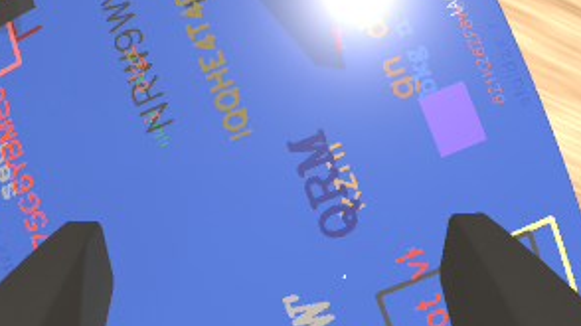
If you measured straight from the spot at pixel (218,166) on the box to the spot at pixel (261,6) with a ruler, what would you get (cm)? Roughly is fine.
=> approximately 4 centimeters
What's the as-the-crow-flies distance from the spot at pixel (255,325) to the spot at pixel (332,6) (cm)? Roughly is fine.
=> approximately 7 centimeters
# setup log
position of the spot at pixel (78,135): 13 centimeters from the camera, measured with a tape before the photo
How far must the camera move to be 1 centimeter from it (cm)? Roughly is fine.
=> 12 centimeters
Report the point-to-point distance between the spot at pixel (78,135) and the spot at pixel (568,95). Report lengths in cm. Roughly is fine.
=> approximately 17 centimeters
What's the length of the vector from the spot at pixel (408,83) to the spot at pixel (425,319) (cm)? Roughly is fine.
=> approximately 5 centimeters
